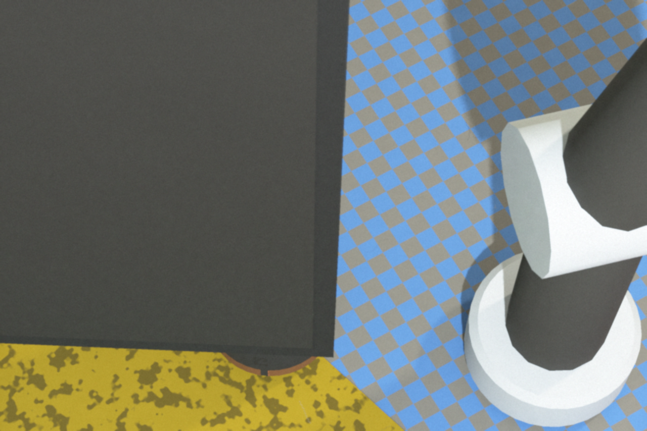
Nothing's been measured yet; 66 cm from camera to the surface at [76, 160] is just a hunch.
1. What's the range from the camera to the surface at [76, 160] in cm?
57
